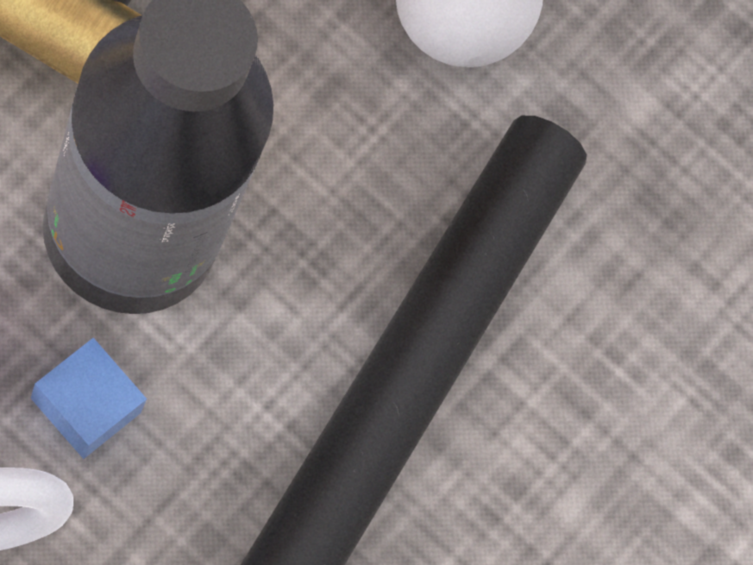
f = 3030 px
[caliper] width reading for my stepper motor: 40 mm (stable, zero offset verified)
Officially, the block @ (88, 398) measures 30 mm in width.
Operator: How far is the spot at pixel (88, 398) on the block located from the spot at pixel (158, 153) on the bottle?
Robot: I get 124 mm.
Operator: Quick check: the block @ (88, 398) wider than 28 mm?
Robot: Yes
